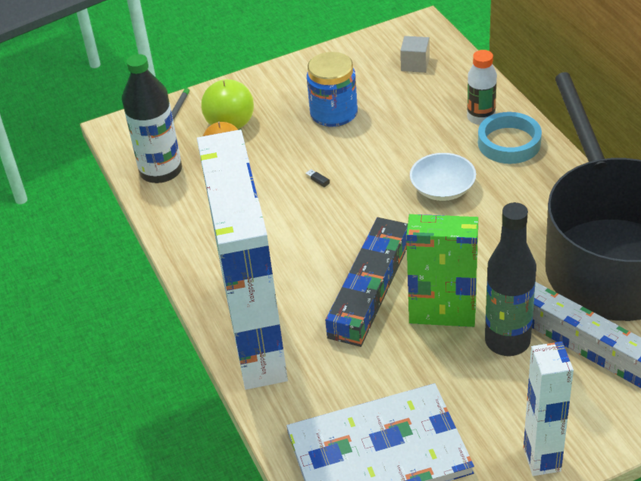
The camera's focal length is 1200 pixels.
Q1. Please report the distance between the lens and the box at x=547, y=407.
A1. 4.4 feet

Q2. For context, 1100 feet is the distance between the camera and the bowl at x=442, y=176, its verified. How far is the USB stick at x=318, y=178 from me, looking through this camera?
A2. 6 feet

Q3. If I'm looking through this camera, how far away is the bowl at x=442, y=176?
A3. 1100 feet can't be right. It looks like about 6 feet.

